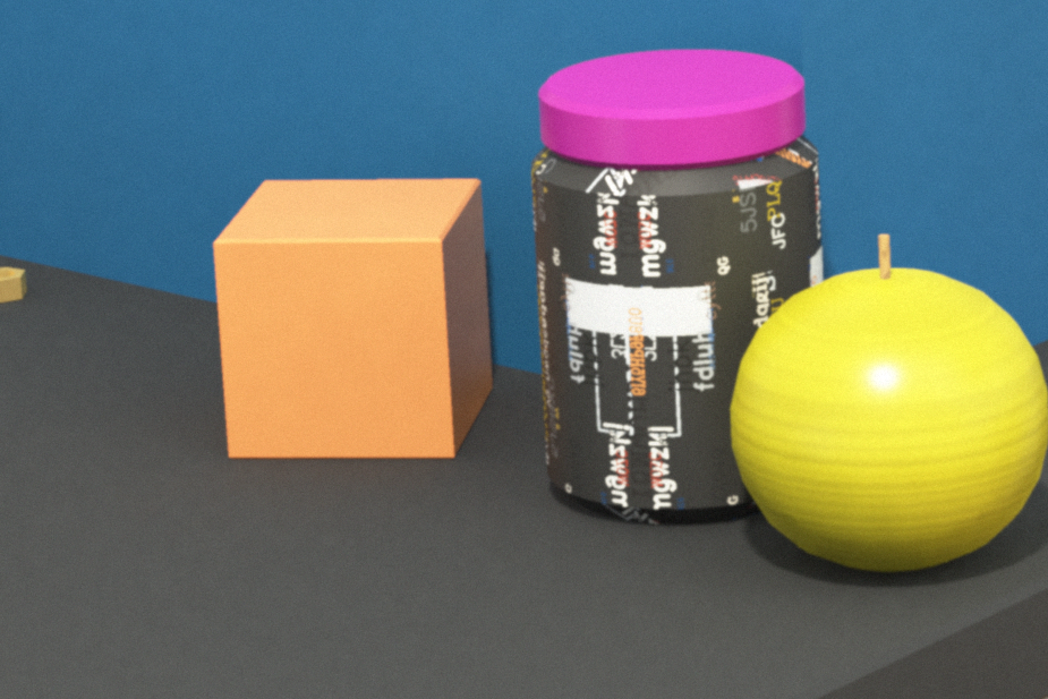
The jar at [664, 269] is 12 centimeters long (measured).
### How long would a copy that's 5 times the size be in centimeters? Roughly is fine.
60 centimeters.

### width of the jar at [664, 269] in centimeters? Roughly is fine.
7 centimeters.

